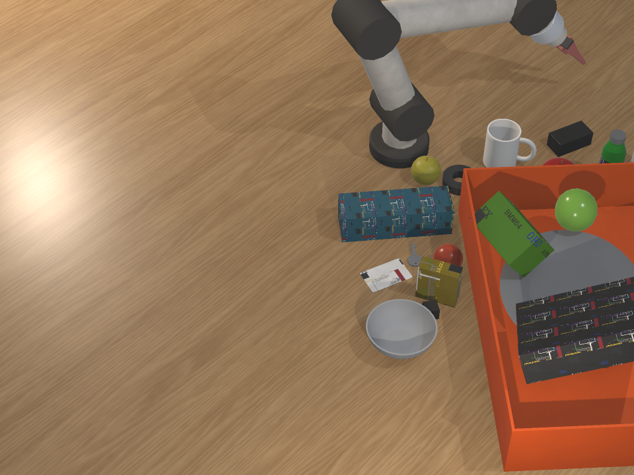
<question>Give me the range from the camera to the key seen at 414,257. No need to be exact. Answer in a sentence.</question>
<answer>I'd say 8 feet.</answer>
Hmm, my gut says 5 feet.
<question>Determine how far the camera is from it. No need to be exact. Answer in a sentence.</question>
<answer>It's 8 feet away.</answer>
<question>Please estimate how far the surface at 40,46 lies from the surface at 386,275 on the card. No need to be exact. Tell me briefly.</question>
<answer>Around 3 feet.</answer>
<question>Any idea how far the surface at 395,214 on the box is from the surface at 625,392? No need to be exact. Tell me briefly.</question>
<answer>Estimated: 2 feet.</answer>
